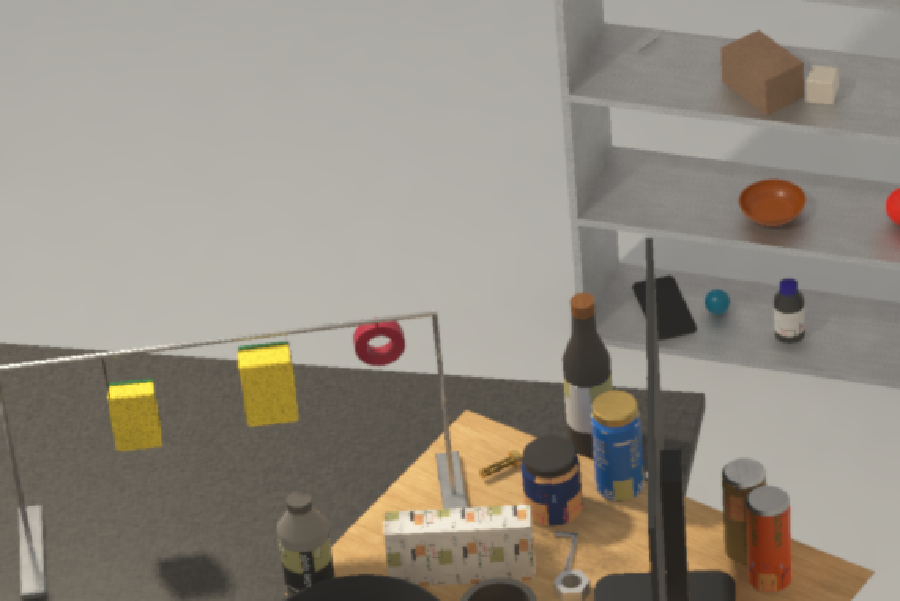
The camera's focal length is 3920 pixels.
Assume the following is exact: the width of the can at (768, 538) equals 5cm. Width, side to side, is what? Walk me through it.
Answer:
Actual size ≈ 5.0 cm (your figure)
There's nothing to calculate: the width is 5.0 cm.
